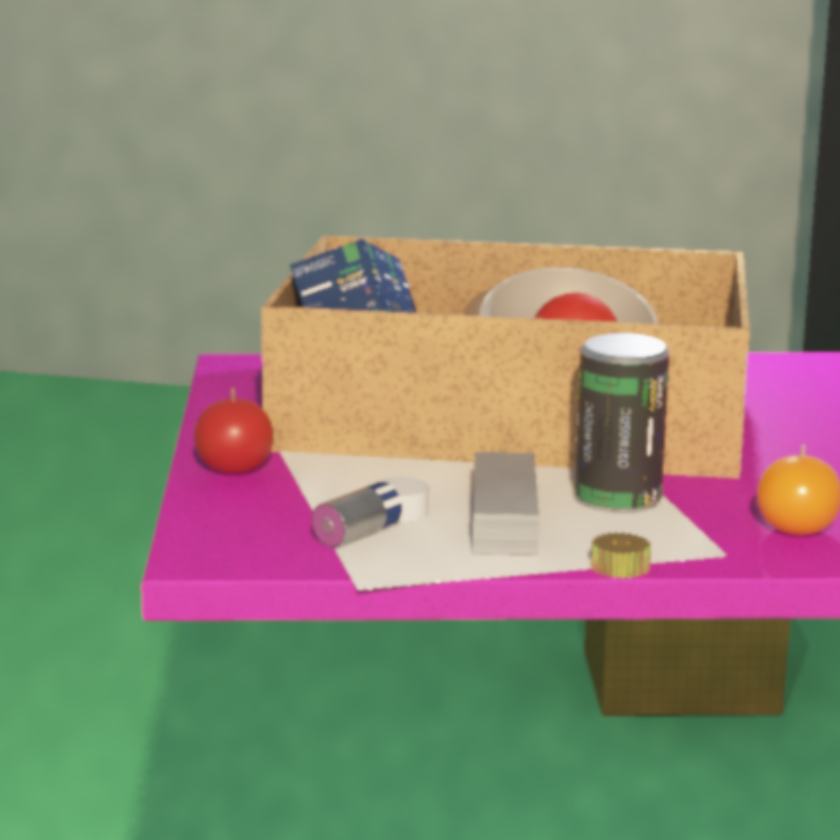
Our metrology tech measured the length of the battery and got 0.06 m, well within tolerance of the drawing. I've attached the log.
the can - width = 0.06 m
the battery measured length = 0.06 m
